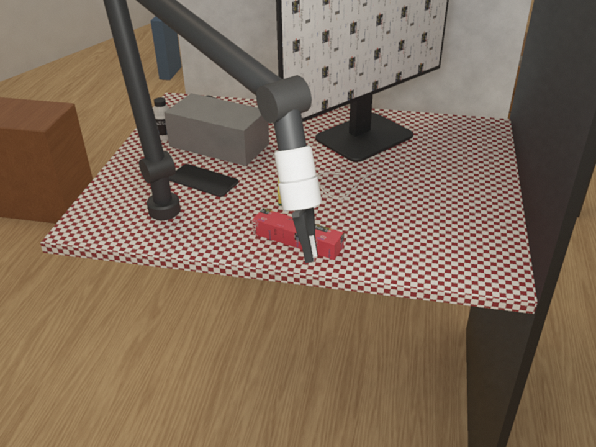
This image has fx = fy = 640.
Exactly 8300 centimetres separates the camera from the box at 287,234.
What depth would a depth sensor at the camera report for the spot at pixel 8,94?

Approximately 383.7 centimetres

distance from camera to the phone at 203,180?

Approximately 149.8 centimetres

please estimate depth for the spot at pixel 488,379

Approximately 163.5 centimetres

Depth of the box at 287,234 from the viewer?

About 129.5 centimetres, going by the photo. Is 8300 centimetres a typo?

